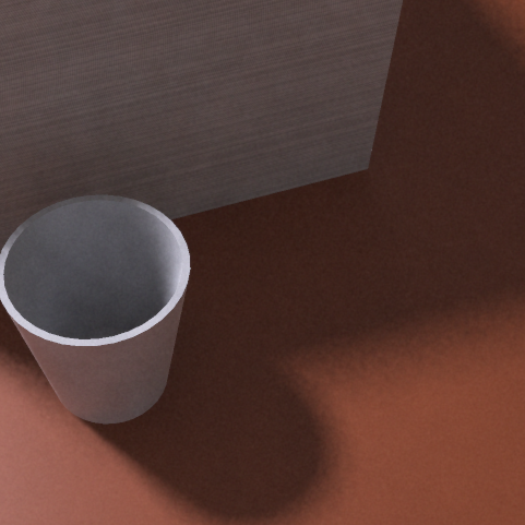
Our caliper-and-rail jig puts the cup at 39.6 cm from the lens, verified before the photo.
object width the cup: 7.1 cm
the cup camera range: 39.6 cm
